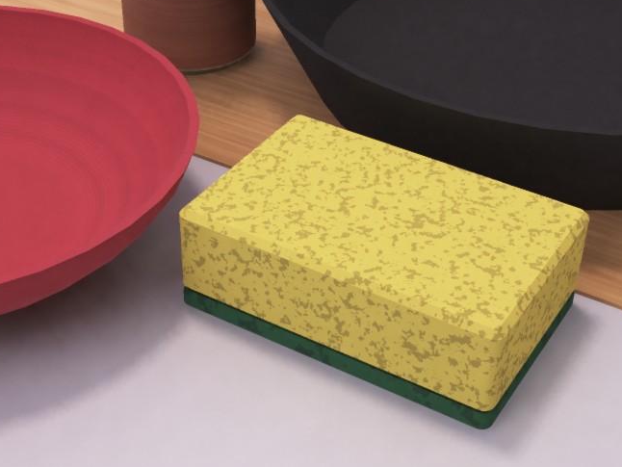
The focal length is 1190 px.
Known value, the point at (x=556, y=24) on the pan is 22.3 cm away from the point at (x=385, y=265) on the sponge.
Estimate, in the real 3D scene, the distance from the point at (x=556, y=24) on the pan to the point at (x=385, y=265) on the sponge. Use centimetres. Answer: 22.3 centimeters
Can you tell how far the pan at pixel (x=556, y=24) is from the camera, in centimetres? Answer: Around 50.5 centimeters
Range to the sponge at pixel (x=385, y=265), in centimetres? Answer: Around 32.2 centimeters
